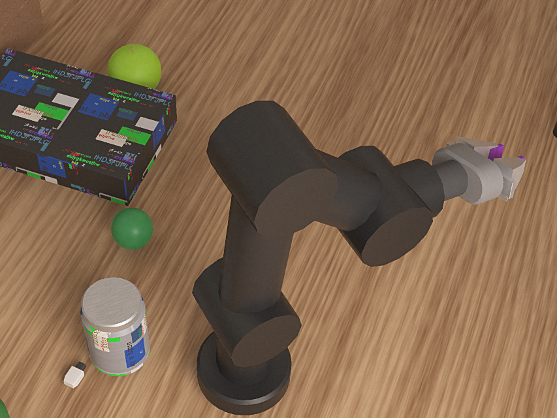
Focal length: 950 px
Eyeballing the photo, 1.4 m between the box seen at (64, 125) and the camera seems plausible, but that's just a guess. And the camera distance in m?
1.328 m

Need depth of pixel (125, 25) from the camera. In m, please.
1.552 m

